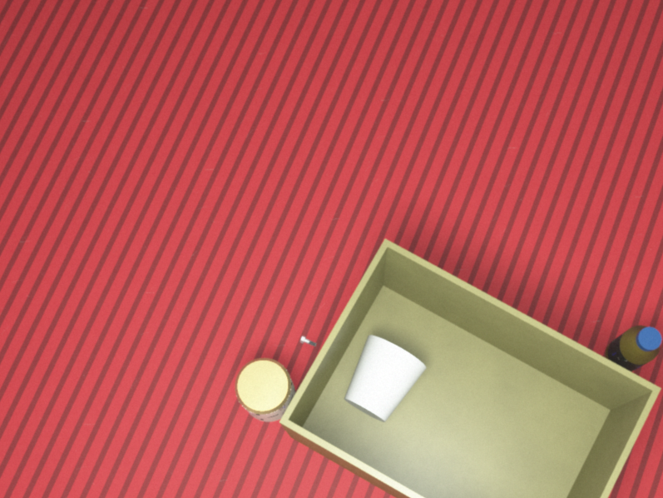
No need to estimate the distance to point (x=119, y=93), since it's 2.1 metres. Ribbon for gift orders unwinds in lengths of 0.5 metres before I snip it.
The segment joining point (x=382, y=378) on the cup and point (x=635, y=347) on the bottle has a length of 0.4 metres.
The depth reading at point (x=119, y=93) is 2.1 metres.
